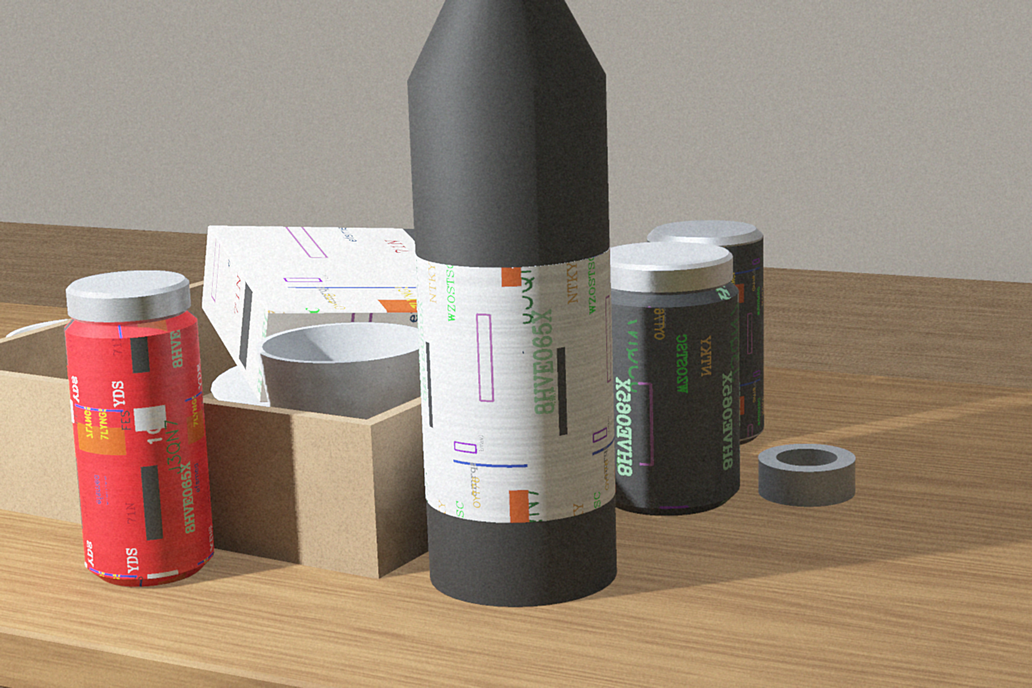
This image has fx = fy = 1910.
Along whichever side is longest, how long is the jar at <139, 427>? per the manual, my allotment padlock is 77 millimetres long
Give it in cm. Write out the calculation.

Distance from the camera: about 89.3 cm
Edge pixels: (126, 272), (150, 586)
Apparent span = sqrt((150 - 126)^2 + (586 - 272)^2) = 315 px
Real span = distance from the camera * apparent span / focal length = 89.3 * 315 / 1910 = 14.7 cm
